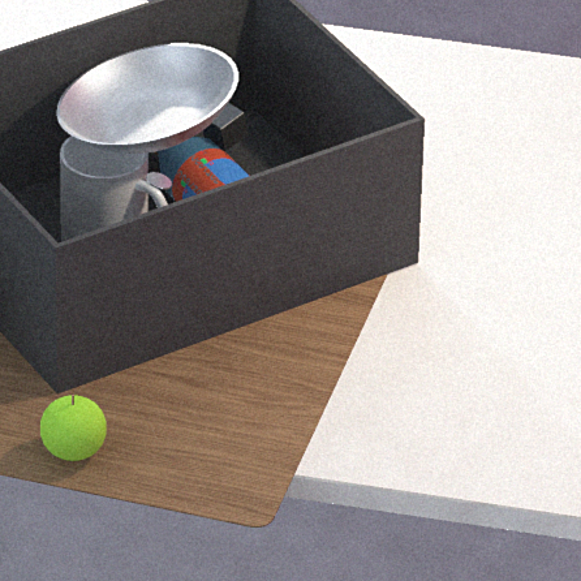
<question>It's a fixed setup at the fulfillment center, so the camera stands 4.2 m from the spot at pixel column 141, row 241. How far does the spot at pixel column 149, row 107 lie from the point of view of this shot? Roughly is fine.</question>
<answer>4.4 m.</answer>
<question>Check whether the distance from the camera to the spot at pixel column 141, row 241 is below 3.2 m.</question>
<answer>Nope.</answer>
